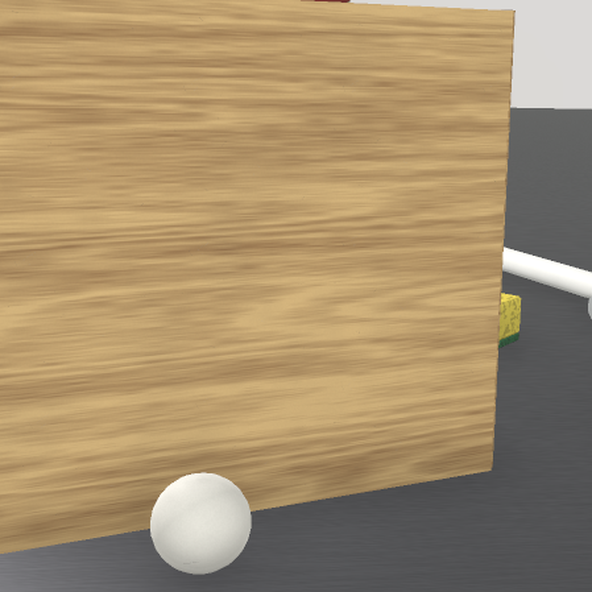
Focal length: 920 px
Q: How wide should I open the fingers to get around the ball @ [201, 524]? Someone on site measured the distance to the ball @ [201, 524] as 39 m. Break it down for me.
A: 39 m can't be right, so I'll go by the picture.
Distance: about 39.0 cm
Edge pixels: (164, 560), (237, 487)
Size in the image = sqrt((237 - 164)^2 + (560 - 487)^2) = 103 px
True size = distance * size in the image / focal length = 39.0 * 103 / 920 = 4.4 cm
